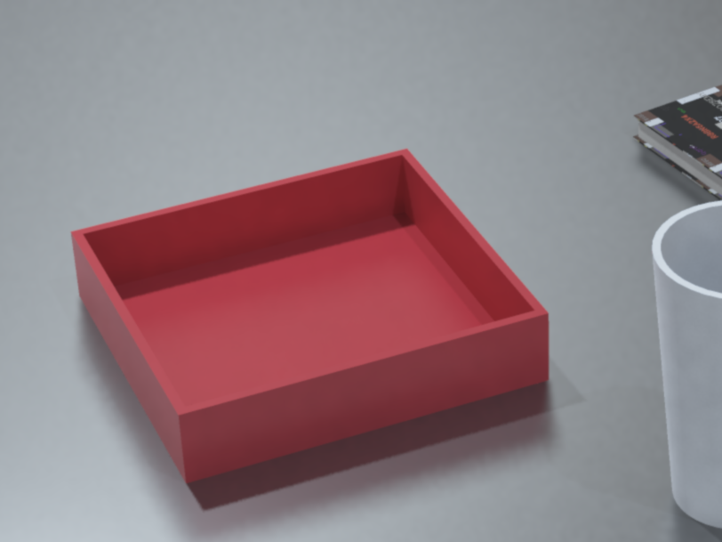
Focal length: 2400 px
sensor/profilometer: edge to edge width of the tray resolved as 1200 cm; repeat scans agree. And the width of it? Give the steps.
1200 cm can't be right, so I'll go by the picture.
Depth: about 100.1 cm
Endpoints: (117, 360), (496, 253)
Apparent span = sqrt((496 - 117)^2 + (360 - 253)^2) = 394 px
True span = depth * apparent span / focal length = 100.1 * 394 / 2400 = 16.4 cm
